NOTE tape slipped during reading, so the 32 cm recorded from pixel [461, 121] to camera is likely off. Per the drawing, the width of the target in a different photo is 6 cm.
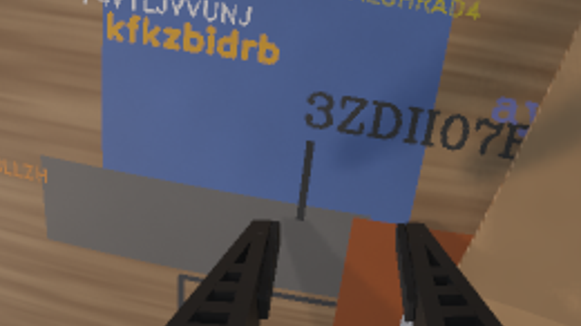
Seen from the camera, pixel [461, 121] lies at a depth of 13 cm.
